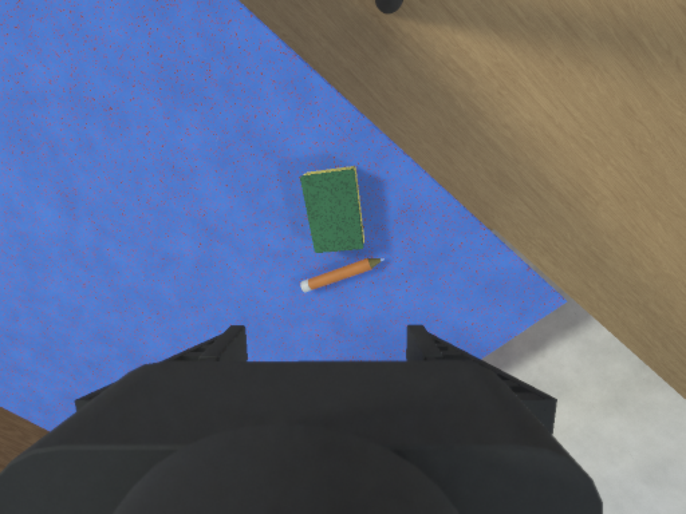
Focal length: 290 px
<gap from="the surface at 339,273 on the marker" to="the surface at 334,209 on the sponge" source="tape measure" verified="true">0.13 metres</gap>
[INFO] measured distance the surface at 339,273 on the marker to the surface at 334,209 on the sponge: 0.13 metres
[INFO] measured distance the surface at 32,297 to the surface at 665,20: 2.125 metres
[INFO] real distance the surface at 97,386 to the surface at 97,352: 0.132 metres
